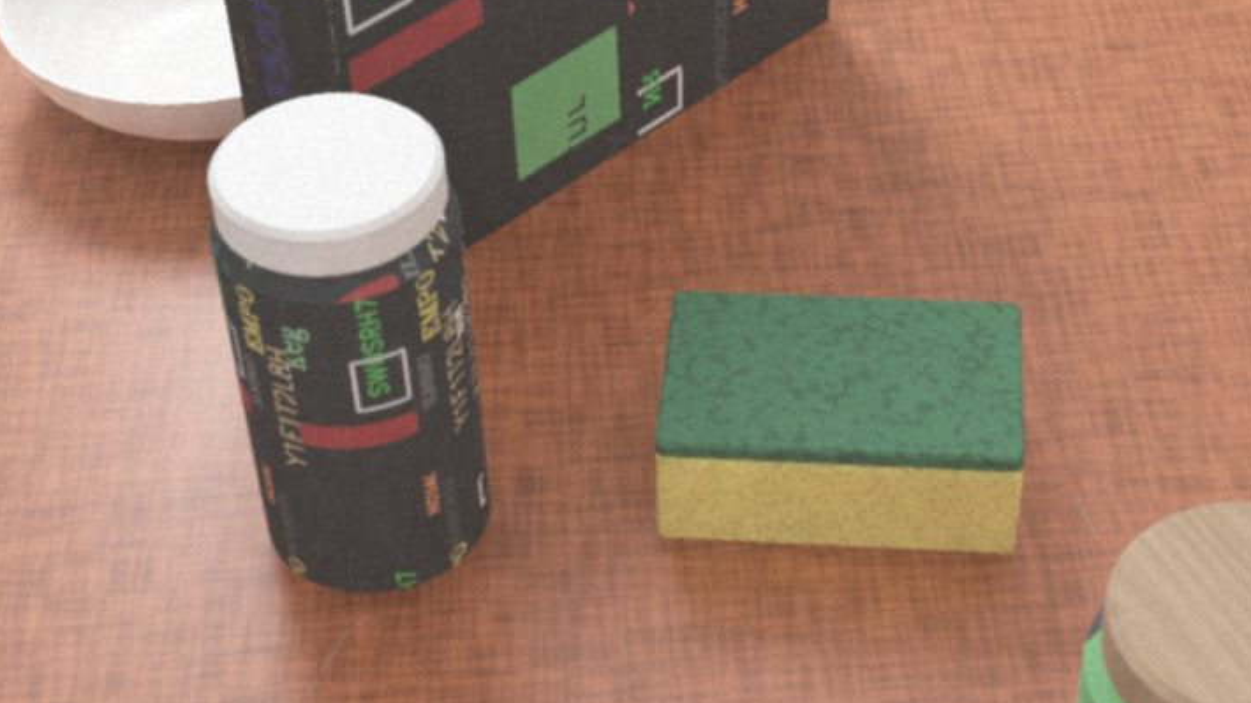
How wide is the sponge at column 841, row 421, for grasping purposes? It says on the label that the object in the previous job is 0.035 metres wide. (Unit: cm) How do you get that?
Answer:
Distance ≈ 67.2 cm
Opposite edges: (658, 414), (1023, 428)
Apparent size = √((1023 - 658)² + (428 - 414)²) = 365 px
Focal length ≈ 2410 px
Real size = distance × apparent size / focal length = 67.2 × 365 / 2410 = 10.2 cm
